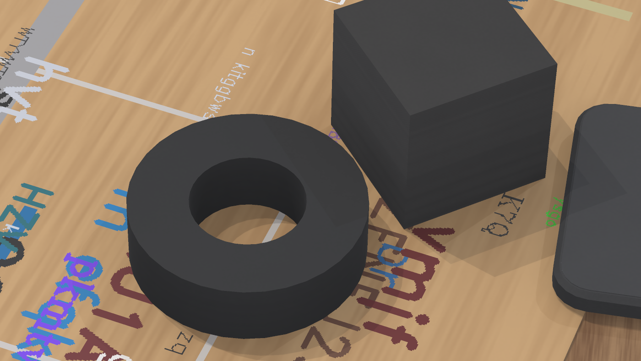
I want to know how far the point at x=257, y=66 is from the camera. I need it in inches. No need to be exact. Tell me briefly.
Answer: 32 inches from the camera.
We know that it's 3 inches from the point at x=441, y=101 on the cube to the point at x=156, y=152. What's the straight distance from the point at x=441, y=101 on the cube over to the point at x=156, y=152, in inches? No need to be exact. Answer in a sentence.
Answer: I get 3 inches.
